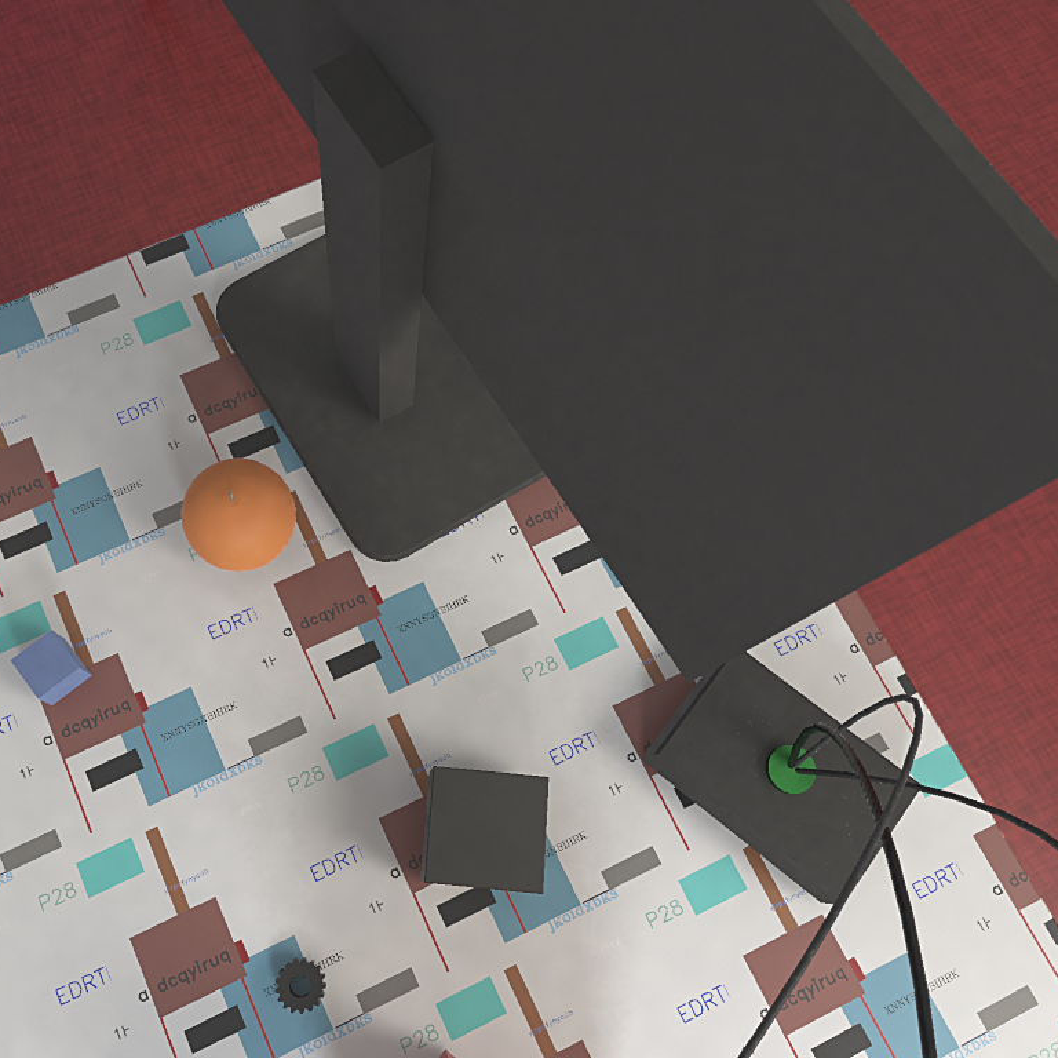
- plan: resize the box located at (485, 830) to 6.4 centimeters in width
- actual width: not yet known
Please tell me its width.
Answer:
6.5 centimeters
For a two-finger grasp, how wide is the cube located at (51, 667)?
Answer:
3.1 centimeters
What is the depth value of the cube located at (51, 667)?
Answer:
63.3 centimeters
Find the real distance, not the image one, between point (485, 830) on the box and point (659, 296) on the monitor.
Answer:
33.5 centimeters
